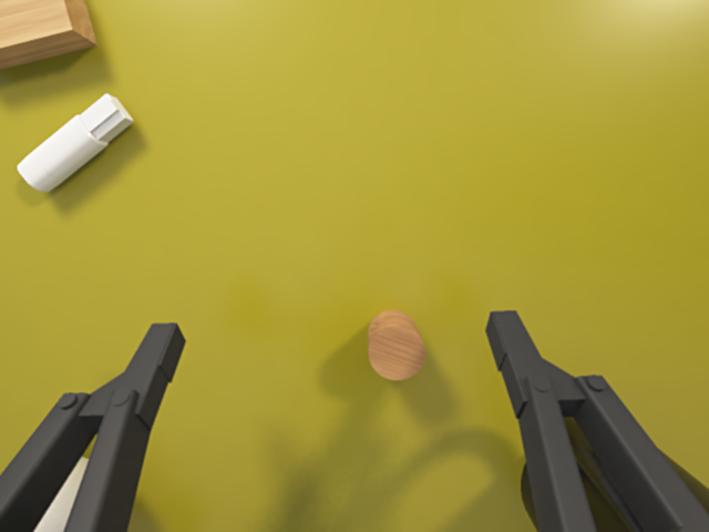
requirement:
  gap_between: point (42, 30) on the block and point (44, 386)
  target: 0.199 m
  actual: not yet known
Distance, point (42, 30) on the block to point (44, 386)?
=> 0.153 m
